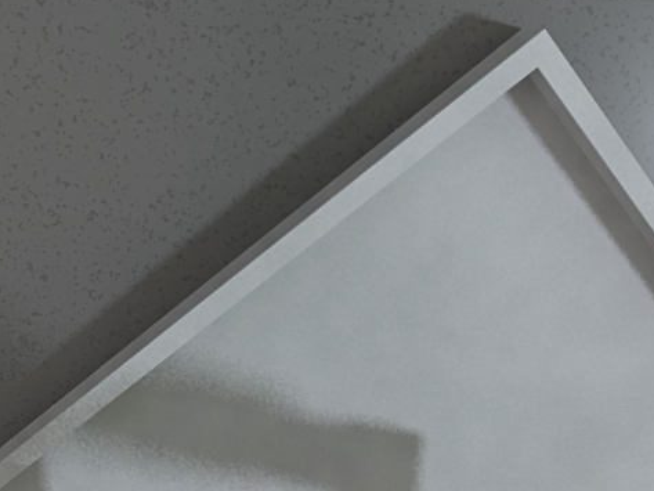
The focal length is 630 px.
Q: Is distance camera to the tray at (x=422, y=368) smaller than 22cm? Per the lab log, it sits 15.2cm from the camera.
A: yes
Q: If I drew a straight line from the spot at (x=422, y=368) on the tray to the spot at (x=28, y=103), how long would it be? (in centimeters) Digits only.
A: 10.7
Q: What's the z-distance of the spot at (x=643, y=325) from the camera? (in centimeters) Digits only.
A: 14.8
